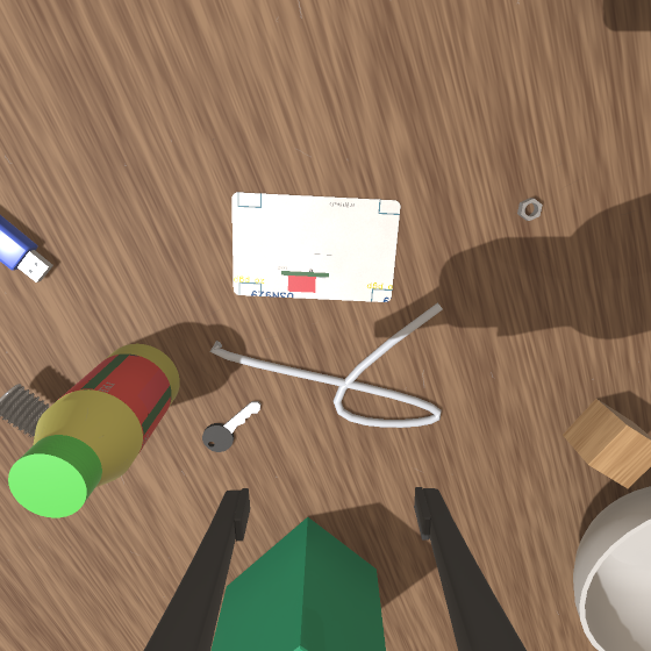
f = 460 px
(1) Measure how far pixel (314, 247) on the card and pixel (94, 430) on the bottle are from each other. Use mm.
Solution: Somewhere around 134 mm.
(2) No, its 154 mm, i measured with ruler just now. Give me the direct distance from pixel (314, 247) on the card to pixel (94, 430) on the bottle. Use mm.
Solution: It comes to 154 mm.
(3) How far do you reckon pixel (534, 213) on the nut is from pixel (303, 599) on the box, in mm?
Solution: I get 269 mm.
